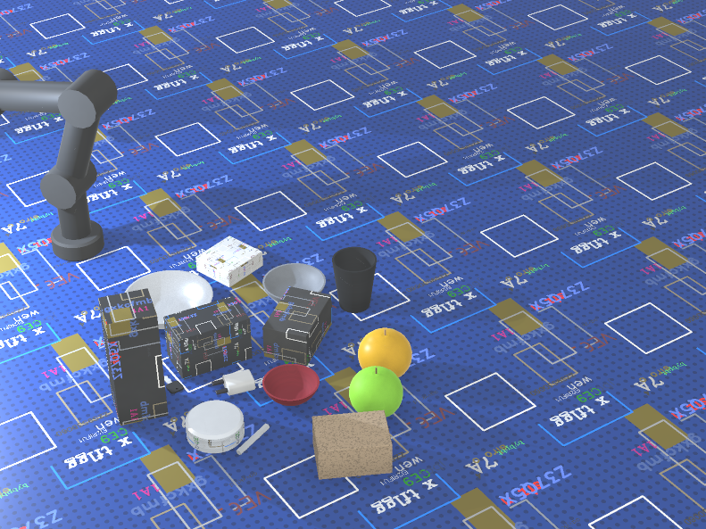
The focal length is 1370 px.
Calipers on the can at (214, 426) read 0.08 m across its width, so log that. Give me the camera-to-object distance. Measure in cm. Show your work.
True size = 8.0 cm, as given
Edges: (186, 426), (244, 426)
Apparent size = 244 - 186 = 58 px
Depth = focal length * true size / apparent size = 1370 * 8.0 / 58 = 189.0 cm
